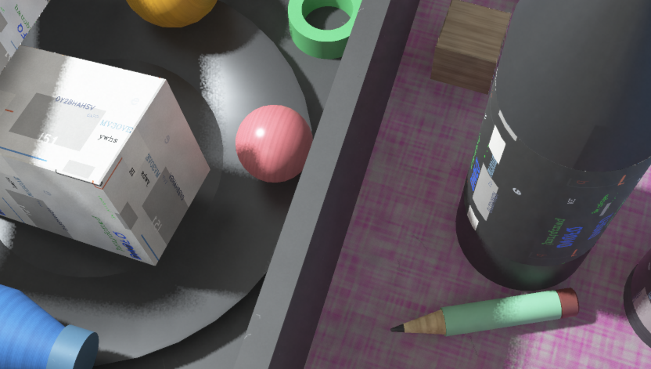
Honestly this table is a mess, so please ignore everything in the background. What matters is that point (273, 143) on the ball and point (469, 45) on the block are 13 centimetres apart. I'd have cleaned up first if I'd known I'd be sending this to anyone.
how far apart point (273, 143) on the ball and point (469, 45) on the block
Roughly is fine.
It comes to 13 centimetres.

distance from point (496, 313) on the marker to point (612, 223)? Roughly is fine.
It comes to 9 centimetres.

